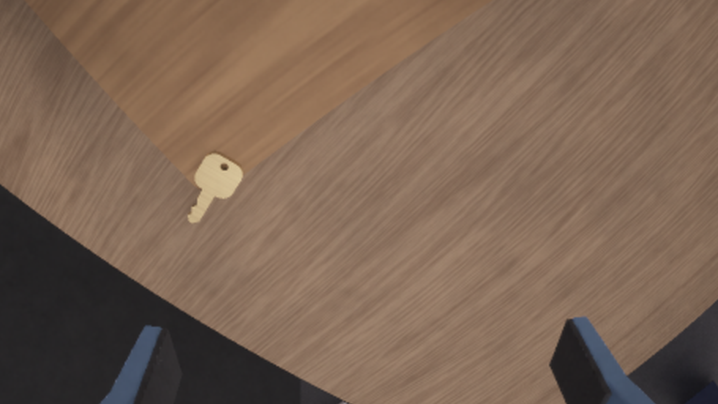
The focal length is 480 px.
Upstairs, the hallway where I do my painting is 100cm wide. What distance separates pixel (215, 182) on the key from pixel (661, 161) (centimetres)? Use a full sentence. In the real scene, pixel (215, 182) on the key and pixel (661, 161) are separated by 24.9cm, point to point.
